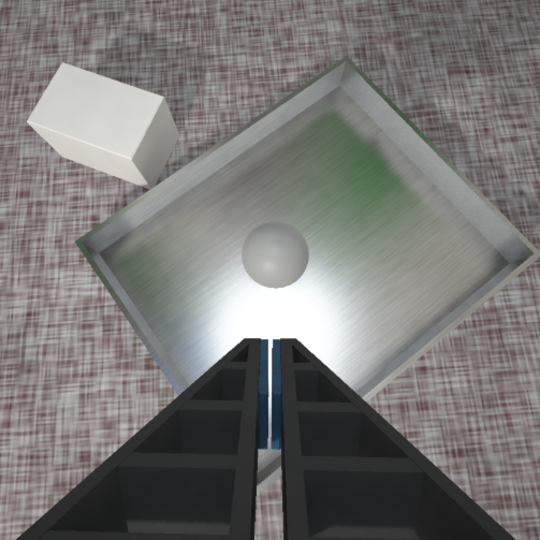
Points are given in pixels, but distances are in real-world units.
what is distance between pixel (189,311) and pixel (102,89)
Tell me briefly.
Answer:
Roughly 14.5 cm in a straight line.
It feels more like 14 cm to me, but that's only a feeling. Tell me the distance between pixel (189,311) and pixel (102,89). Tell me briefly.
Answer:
approx 14.5 cm
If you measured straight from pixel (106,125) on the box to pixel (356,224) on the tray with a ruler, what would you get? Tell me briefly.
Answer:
Somewhere around 16.6 cm.
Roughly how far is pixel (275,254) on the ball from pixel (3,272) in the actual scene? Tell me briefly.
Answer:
approx 18.2 cm
